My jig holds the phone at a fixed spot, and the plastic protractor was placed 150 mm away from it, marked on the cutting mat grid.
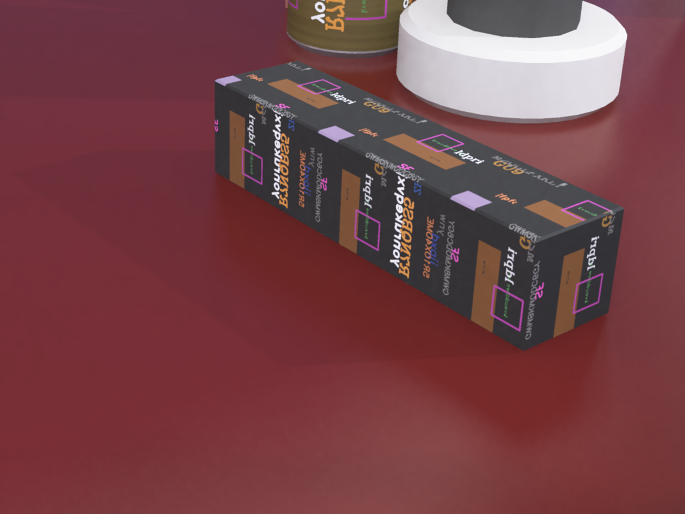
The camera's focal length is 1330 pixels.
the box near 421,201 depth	455 mm
